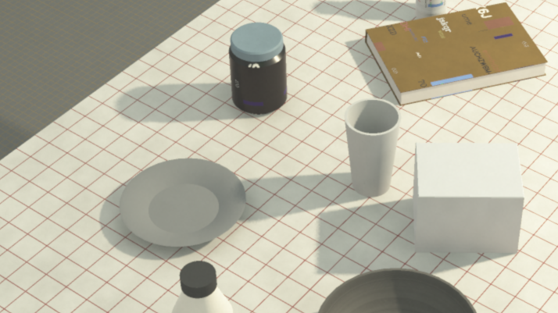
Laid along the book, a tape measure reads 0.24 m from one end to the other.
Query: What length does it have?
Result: 0.24 m.
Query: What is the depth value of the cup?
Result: 1.72 m.
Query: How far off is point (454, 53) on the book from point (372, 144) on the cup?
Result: 0.33 m.
